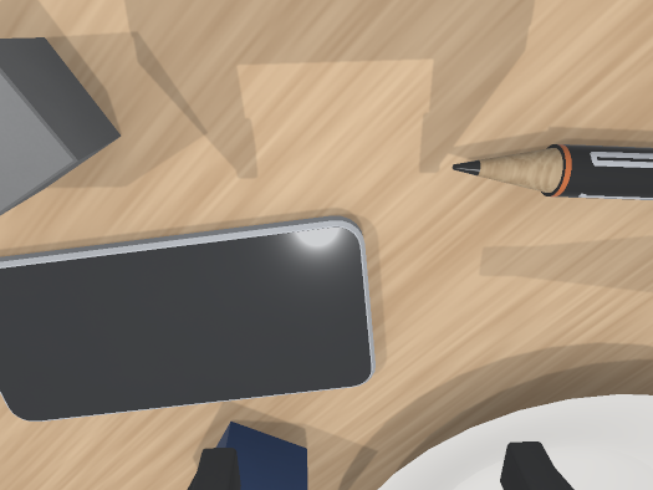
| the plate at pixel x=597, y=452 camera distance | 229 millimetres. |
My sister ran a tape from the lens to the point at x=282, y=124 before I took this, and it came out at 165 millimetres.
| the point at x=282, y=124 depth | 165 millimetres. |
